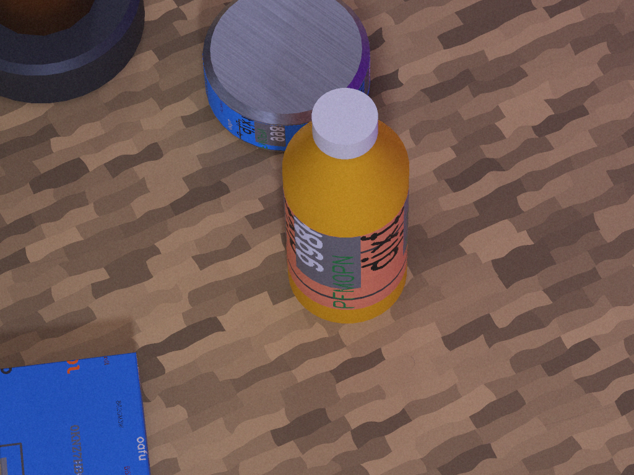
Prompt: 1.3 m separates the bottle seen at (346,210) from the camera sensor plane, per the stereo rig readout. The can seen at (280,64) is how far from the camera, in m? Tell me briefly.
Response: Depth: 1.43 m.

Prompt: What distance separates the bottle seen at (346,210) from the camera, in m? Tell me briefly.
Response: That's 1.3 m.

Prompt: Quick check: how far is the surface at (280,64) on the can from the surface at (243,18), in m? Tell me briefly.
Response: It comes to 0.03 m.

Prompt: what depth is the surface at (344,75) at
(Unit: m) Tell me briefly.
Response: The depth is 1.42 m.

